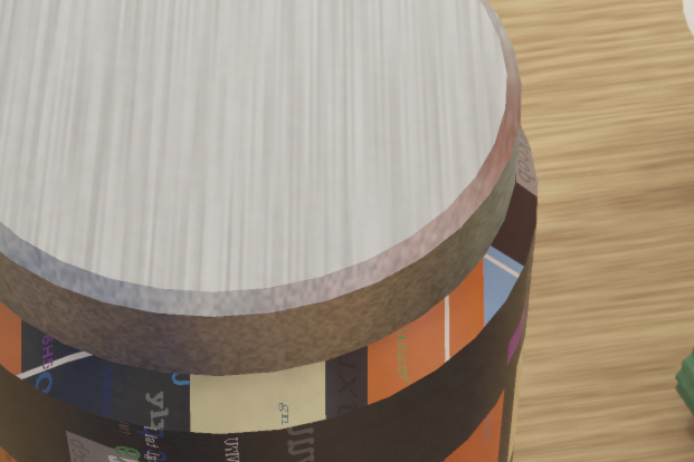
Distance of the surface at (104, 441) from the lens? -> 0.251 m
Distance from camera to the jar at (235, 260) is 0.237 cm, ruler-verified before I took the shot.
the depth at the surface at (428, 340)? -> 0.251 m
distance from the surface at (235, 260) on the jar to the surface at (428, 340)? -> 0.029 m
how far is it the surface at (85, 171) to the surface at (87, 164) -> 0.001 m
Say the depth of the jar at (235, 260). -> 0.237 cm can't be right. It looks like about 0.237 m.
